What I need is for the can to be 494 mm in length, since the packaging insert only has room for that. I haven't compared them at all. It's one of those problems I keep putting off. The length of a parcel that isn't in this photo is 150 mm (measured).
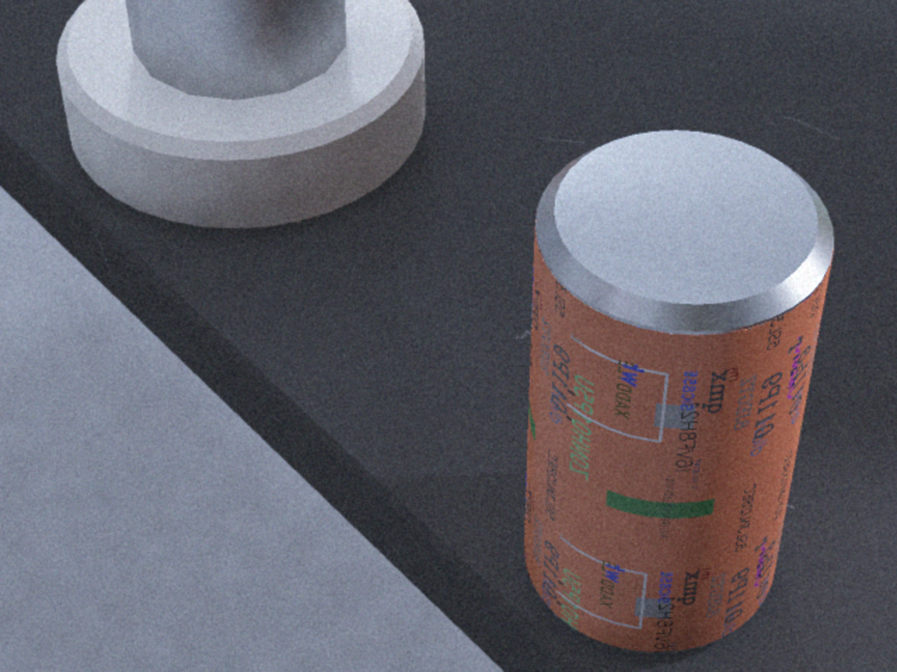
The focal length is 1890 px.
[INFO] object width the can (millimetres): 64
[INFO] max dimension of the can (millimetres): 132
